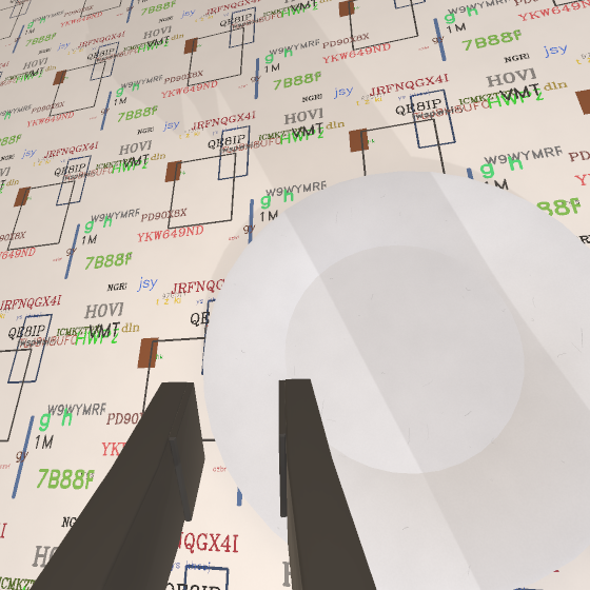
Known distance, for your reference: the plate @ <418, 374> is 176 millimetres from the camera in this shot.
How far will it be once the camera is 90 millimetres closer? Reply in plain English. It works out to 86 millimetres.
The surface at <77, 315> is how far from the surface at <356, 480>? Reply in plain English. 201 millimetres
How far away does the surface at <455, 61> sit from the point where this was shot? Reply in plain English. The camera is 244 millimetres from the surface at <455, 61>.
